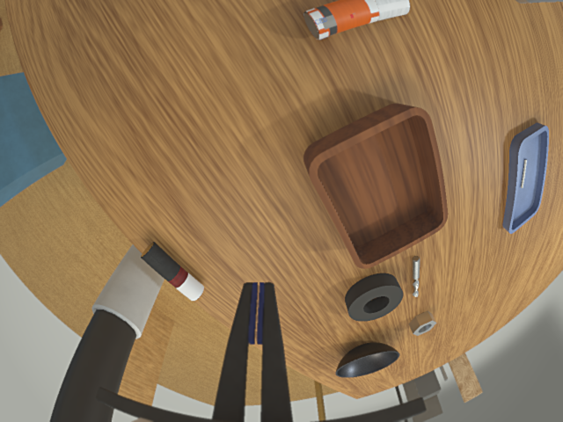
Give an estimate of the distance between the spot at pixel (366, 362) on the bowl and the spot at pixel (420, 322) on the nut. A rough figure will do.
14 cm
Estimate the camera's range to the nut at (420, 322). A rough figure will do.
27 cm
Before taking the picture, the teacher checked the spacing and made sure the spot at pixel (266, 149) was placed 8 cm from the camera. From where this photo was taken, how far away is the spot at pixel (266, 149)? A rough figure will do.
8 cm
